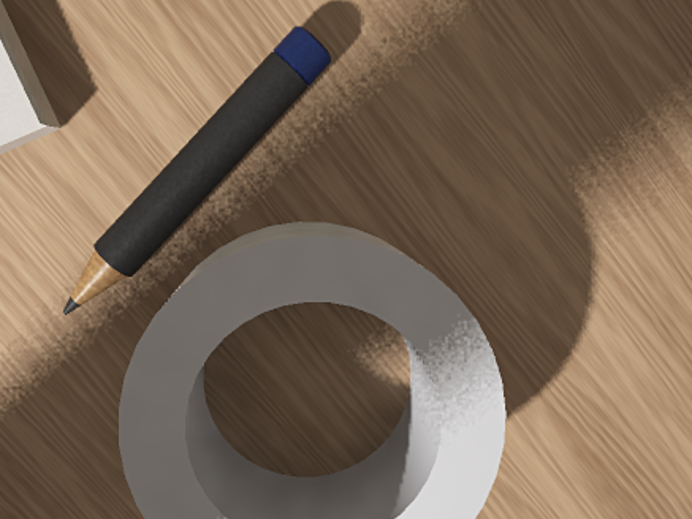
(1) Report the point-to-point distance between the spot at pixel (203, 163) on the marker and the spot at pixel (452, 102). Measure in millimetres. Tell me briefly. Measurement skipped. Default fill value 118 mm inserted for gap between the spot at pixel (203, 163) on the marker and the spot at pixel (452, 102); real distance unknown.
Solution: Somewhere around 90 mm.
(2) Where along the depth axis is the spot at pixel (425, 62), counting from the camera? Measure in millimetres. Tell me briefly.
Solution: Looks like 238 mm.
